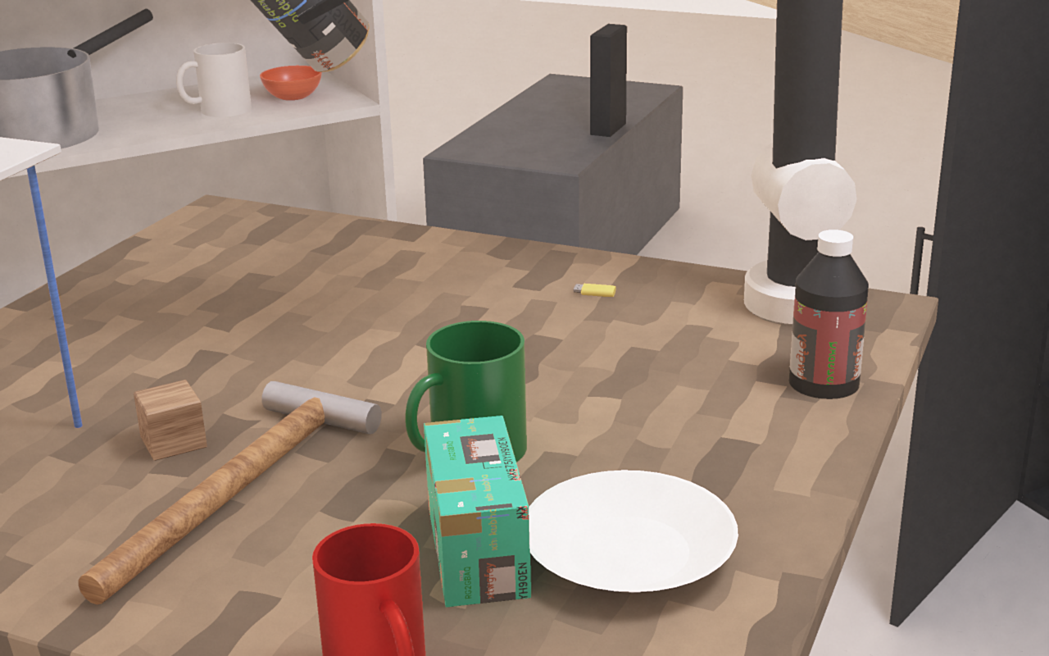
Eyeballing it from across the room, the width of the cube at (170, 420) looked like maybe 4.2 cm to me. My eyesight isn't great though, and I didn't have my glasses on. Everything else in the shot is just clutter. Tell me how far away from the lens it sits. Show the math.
Actual size ≈ 5.3 cm
Edge pixels: (140, 427), (202, 412)
Size in pixels = √((202 - 140)² + (427 - 412)²) = 64 px
Focal length ≈ 1390 px
Depth = focal length × actual size / size in pixels = 1390 × 5.3 / 64 = 115.1 cm
